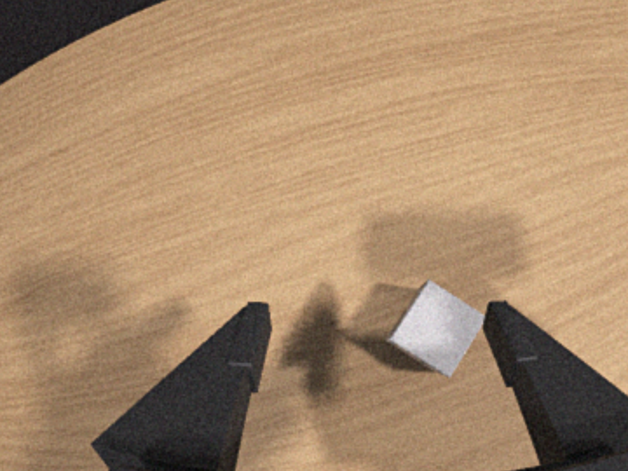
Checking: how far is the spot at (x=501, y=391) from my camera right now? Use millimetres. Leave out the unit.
171
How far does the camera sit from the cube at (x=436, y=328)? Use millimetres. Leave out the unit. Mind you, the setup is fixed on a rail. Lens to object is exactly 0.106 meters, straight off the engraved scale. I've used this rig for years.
106
